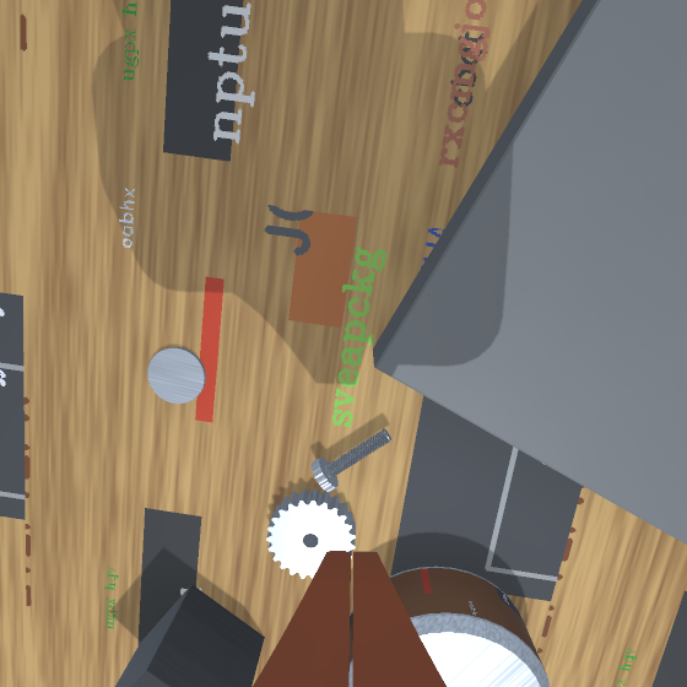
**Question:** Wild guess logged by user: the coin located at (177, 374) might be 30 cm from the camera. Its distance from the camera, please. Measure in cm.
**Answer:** 18.6

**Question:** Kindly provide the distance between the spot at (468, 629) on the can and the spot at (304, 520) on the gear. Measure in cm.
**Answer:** 7.5

